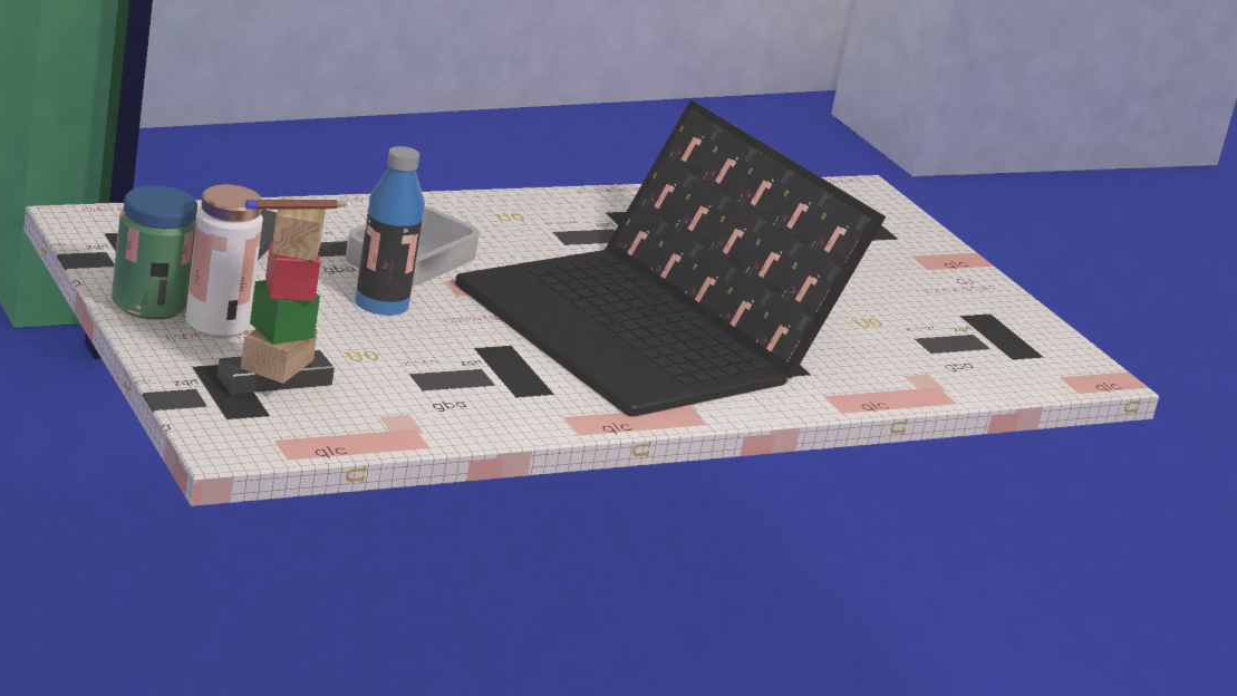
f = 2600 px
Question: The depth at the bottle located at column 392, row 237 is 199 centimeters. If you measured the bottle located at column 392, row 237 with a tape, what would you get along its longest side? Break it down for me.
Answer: Distance from the camera = 199.0 cm, as given
Edges: (379, 313), (405, 148)
Span in pixels = sqrt((405 - 379)^2 + (313 - 148)^2) = 167 px
Physical span = distance from the camera * span in pixels / focal length = 199.0 * 167 / 2600 = 12.8 cm
